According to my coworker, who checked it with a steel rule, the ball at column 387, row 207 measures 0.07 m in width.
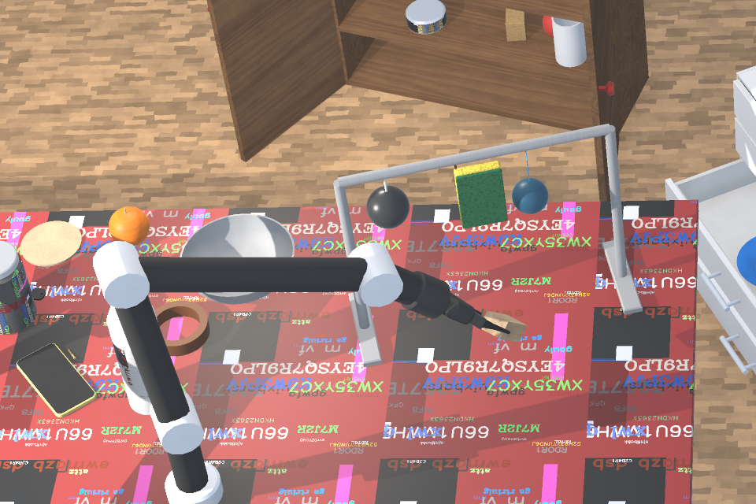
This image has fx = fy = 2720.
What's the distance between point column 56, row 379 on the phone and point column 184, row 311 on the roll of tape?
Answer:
In the real scene, point column 56, row 379 on the phone and point column 184, row 311 on the roll of tape are separated by 0.26 m, point to point.
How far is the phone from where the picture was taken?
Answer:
Along the camera's viewing axis, the phone is 4.69 m out.
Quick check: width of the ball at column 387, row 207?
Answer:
The width of the ball at column 387, row 207 is 0.07 m.
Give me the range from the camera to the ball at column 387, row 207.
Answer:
The camera depth at the ball at column 387, row 207 is 4.46 m.
